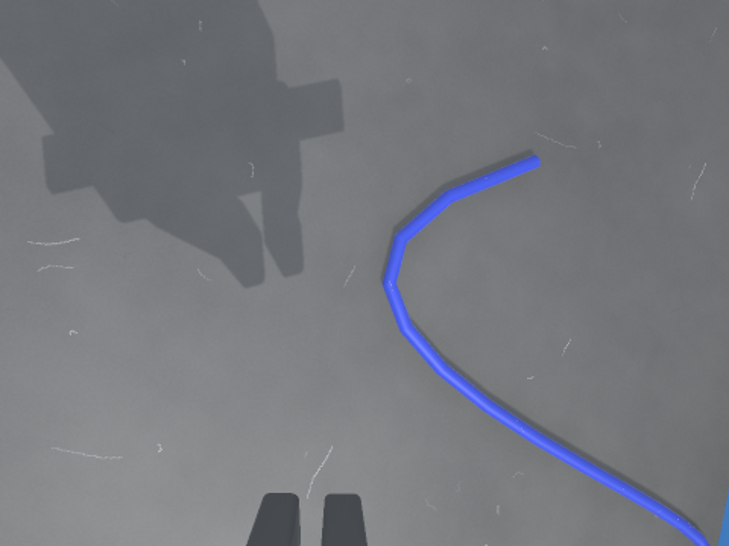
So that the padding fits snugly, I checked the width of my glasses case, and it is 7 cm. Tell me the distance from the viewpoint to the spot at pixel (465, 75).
22.3 cm
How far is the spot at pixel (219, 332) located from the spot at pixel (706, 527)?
23.7 cm
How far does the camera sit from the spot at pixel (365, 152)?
20.7 cm
